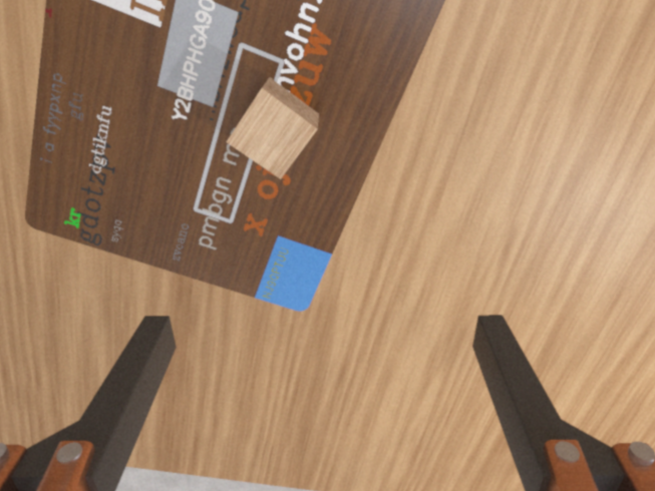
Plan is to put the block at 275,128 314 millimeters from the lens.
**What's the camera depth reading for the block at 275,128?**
It's about 296 millimeters away.

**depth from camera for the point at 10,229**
The depth is 374 millimeters.

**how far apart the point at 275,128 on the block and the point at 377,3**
I get 100 millimeters.

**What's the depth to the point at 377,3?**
The depth is 299 millimeters.

